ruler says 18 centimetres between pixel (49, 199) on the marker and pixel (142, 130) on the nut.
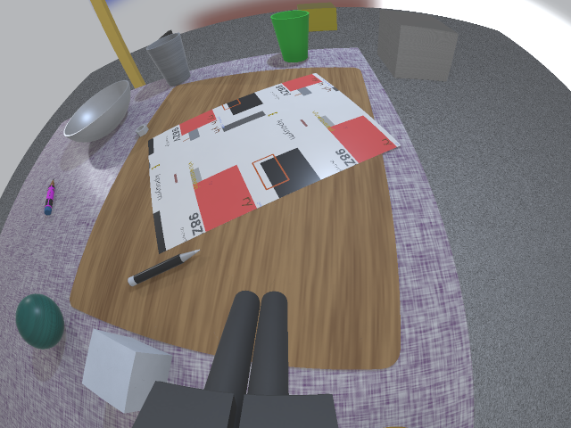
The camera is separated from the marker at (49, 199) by 24.8 centimetres.
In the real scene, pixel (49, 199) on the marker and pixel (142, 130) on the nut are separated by 18 centimetres, point to point.
